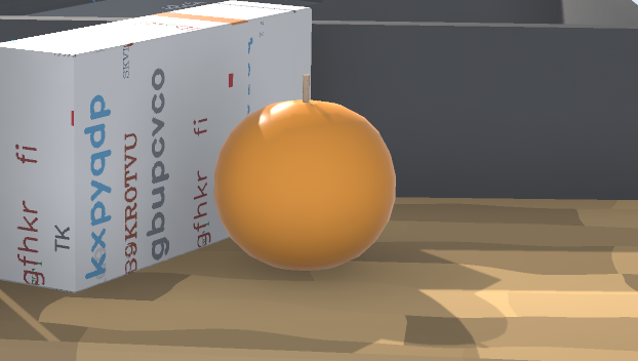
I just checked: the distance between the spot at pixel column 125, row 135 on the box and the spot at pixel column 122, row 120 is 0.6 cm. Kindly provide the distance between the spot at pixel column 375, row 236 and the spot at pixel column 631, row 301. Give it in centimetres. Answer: Straight line: 9.3 cm.
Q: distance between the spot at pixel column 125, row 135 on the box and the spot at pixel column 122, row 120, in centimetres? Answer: 0.6 cm, going by the figure you gave.
